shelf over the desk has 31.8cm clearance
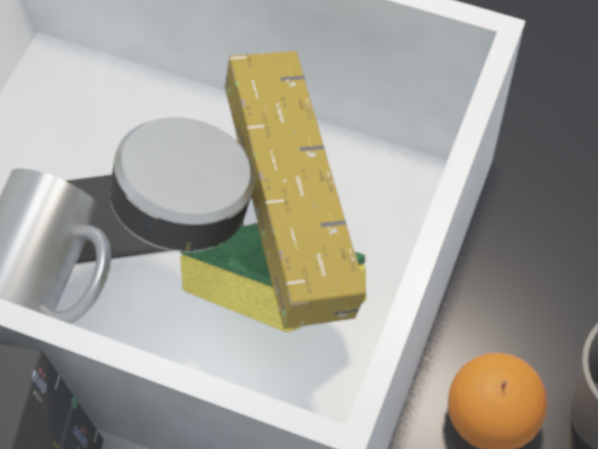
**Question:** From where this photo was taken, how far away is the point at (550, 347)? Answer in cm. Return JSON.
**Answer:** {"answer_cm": 75.9}

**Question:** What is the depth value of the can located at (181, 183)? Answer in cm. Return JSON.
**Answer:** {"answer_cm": 63.7}

